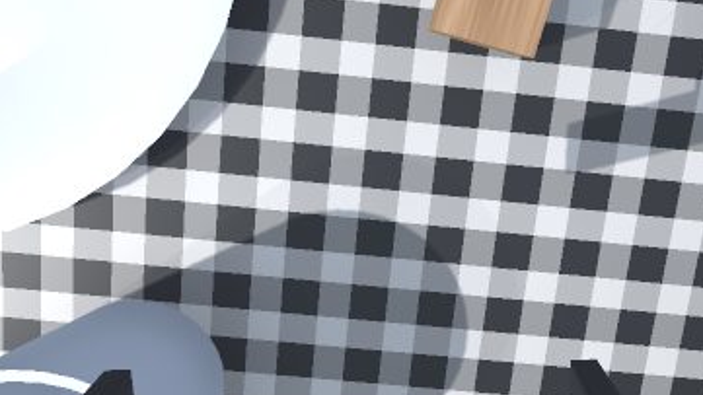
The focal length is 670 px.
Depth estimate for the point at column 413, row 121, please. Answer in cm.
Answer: 22.6
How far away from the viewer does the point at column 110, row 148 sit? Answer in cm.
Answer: 21.8
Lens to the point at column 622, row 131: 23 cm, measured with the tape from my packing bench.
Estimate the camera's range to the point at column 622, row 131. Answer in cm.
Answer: 23
